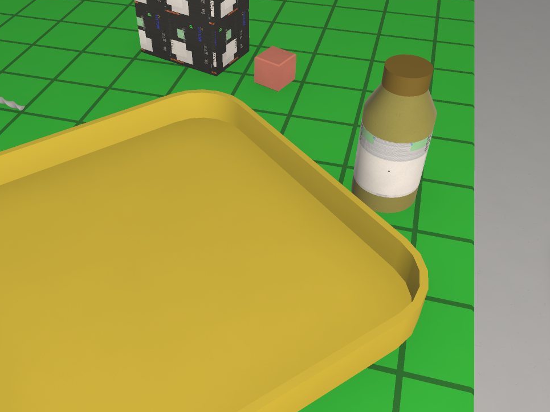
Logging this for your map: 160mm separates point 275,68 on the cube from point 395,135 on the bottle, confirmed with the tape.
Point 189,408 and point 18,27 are 439mm apart.
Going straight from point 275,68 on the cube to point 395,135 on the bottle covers 160mm.
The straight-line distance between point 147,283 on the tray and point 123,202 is 70mm.
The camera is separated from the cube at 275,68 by 457mm.
